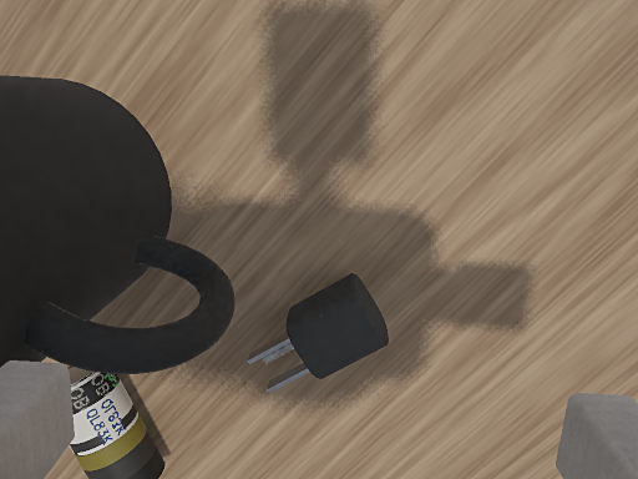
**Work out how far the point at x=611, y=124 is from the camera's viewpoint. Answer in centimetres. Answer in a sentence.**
Measured from the camera, the point at x=611, y=124 is 18 cm away.

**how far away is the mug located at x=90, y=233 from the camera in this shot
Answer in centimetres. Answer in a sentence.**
Along the camera's viewing axis, the mug located at x=90, y=233 is 13.5 cm out.

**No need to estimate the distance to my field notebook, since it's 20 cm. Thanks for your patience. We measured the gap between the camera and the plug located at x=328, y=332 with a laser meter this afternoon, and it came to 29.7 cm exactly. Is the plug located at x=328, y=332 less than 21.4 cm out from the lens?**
No

